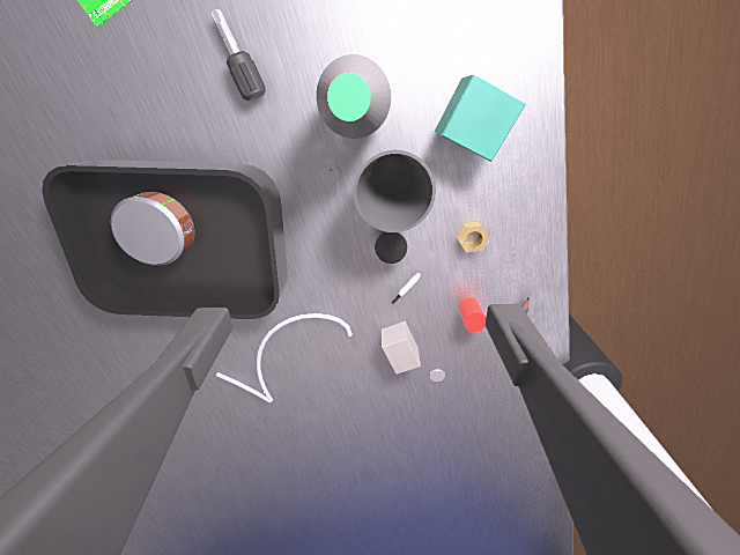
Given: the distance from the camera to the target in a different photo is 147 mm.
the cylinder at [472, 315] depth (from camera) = 447 mm
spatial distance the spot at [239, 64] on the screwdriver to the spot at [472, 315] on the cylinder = 375 mm
